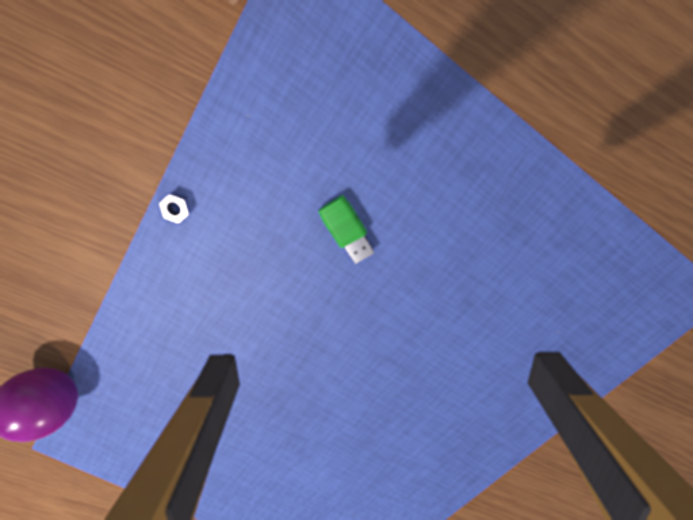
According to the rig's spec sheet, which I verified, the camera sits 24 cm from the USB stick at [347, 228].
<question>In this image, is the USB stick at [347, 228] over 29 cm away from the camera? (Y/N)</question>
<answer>N</answer>
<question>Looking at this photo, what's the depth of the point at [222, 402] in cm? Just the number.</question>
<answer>11.8</answer>
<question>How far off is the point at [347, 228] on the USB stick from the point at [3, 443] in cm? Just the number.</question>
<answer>39.5</answer>
